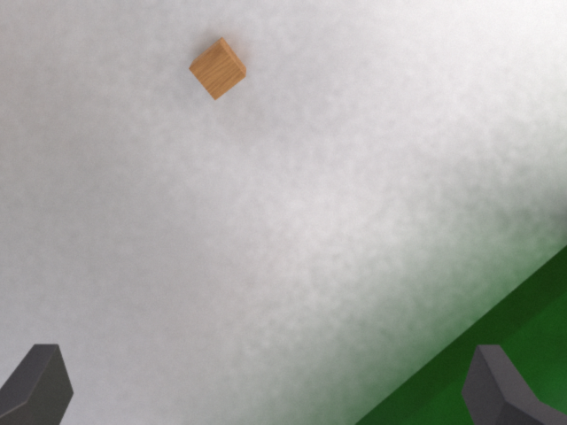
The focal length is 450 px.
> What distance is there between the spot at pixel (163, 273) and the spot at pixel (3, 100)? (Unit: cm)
The direct distance between the spot at pixel (163, 273) and the spot at pixel (3, 100) works out to 21.1 cm.
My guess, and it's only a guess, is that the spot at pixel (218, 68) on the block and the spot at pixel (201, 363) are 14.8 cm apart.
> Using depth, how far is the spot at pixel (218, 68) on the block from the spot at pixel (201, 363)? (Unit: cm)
The segment joining the spot at pixel (218, 68) on the block and the spot at pixel (201, 363) has a length of 35 cm.
